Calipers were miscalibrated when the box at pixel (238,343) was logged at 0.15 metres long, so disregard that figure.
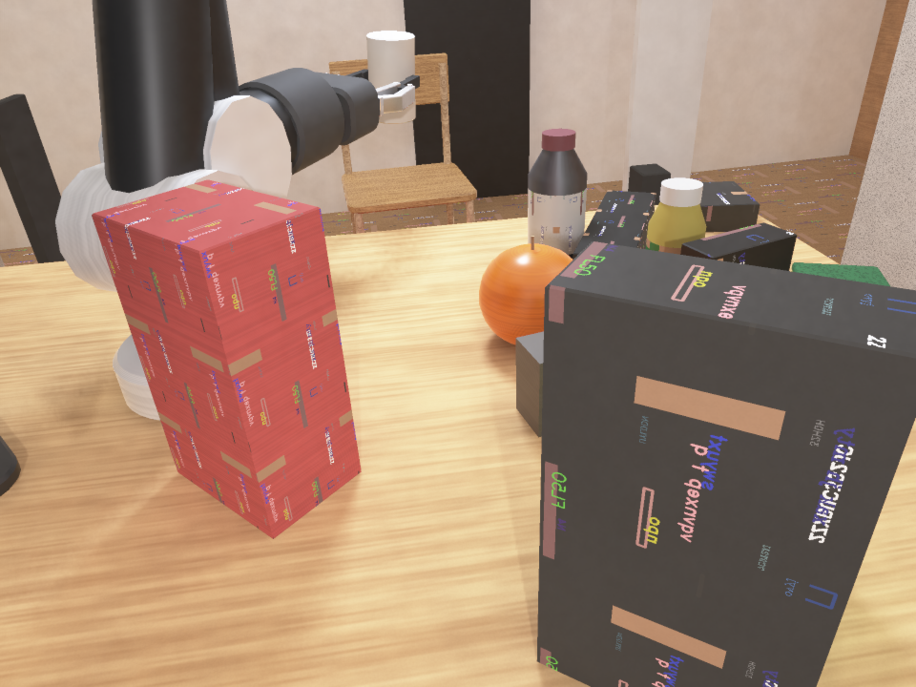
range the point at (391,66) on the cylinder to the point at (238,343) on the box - 0.451 metres
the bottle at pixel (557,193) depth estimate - 0.593 metres
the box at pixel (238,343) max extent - 0.184 metres
